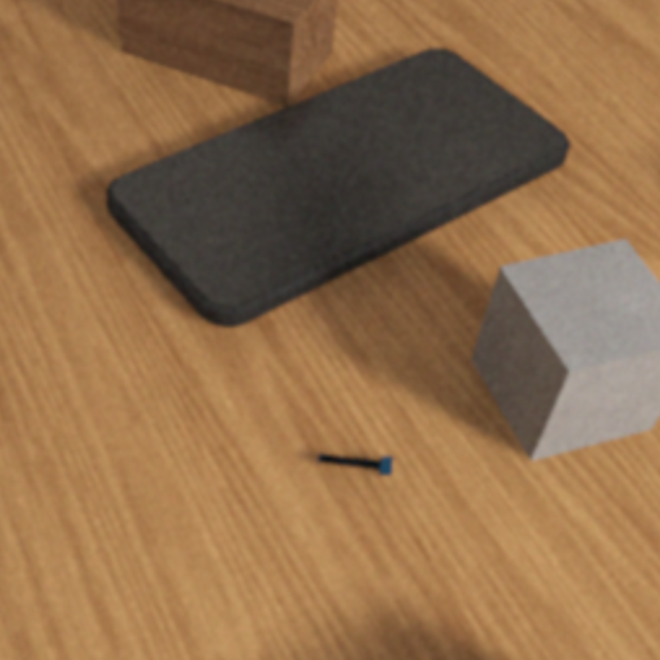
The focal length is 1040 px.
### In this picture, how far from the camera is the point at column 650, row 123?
37.1 cm

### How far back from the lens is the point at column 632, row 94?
38.2 cm

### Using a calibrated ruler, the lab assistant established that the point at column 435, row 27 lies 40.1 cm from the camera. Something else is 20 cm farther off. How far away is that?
60.1 cm

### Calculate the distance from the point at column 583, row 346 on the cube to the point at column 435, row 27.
19.2 cm

